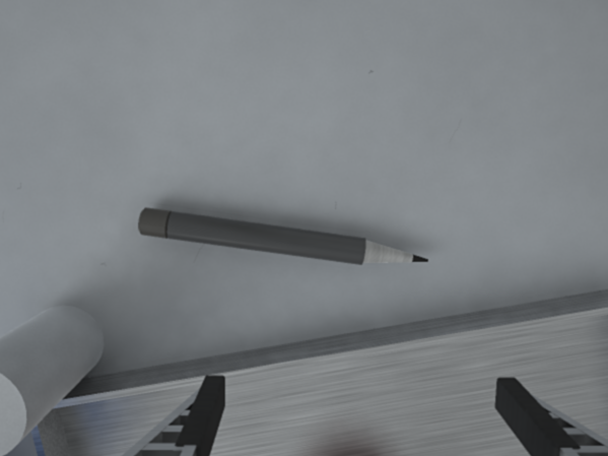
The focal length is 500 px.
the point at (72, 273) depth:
237 millimeters
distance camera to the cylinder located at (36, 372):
185 millimeters
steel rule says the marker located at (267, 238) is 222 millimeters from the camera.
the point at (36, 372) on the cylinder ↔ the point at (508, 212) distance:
208 millimeters
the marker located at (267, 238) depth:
222 millimeters
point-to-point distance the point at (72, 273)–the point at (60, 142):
61 millimeters
